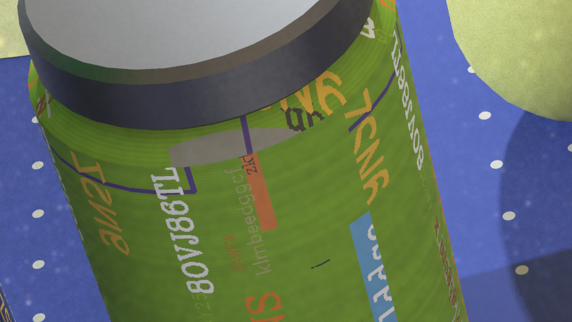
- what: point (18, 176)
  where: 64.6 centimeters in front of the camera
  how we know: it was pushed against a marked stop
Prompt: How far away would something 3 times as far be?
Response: That would be 193.8 centimeters.

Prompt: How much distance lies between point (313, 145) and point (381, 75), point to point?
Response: I get 2.1 centimeters.

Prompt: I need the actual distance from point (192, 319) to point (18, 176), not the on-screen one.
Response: Straight line: 17.8 centimeters.

